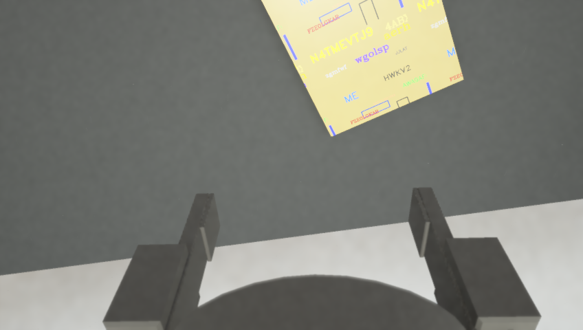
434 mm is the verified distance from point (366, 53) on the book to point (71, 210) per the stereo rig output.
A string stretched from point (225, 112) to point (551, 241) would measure 674 mm.
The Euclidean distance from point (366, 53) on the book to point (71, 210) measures 434 mm.
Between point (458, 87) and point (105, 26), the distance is 387 mm.
